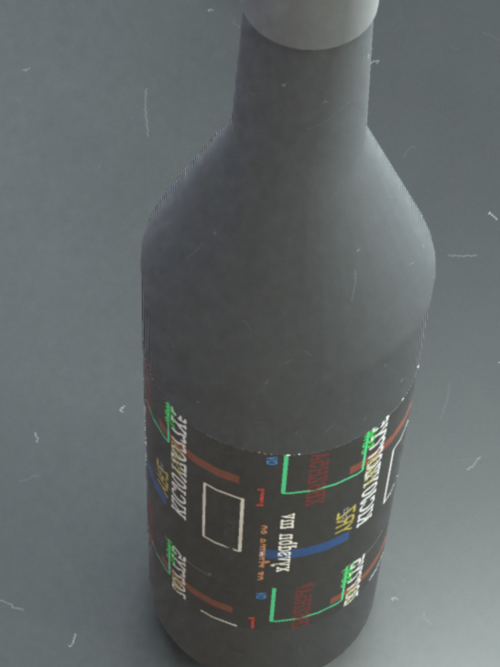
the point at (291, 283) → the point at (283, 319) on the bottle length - 11 mm
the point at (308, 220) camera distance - 463 mm
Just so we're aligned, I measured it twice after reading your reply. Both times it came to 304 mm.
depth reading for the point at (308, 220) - 304 mm
